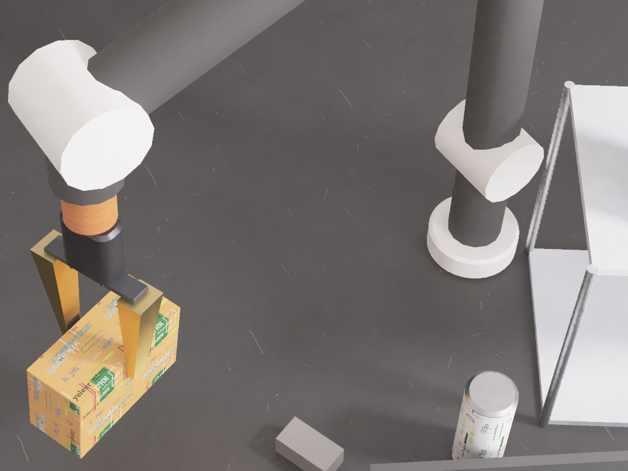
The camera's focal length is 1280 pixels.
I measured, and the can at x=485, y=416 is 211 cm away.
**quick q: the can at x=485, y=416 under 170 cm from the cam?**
no

